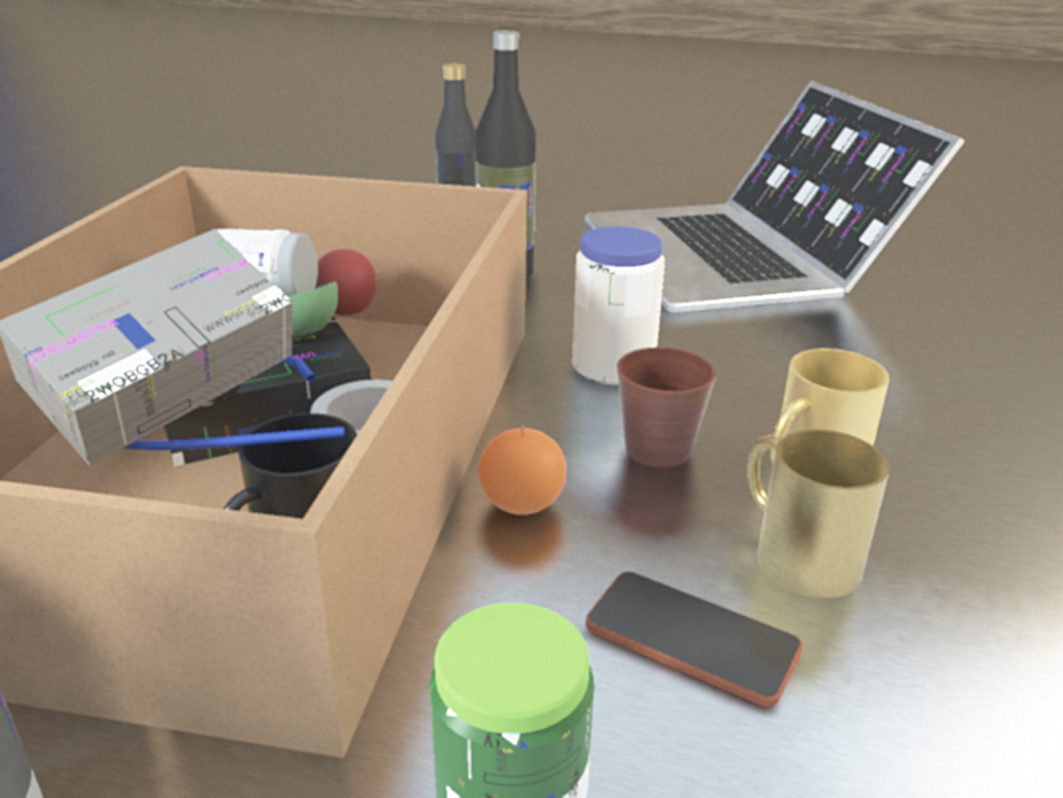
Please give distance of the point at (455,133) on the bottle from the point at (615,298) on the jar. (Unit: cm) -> 51.8 centimetres
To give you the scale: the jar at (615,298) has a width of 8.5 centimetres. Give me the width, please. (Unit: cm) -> 8.5 centimetres
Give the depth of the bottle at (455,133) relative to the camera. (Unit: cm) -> 129.8 centimetres
